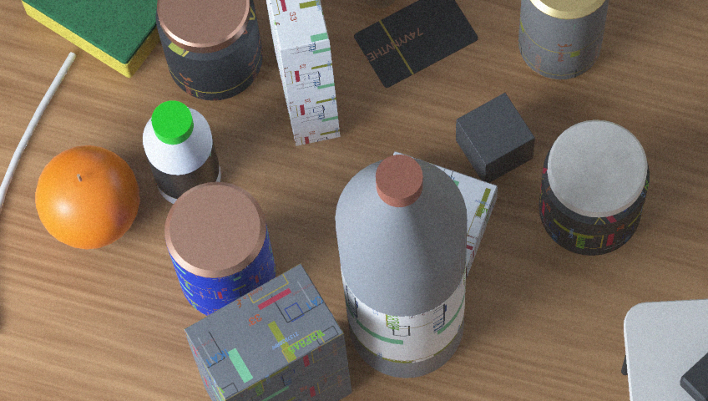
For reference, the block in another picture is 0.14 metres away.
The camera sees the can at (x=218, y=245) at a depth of 1.64 metres.
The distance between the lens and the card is 1.81 metres.
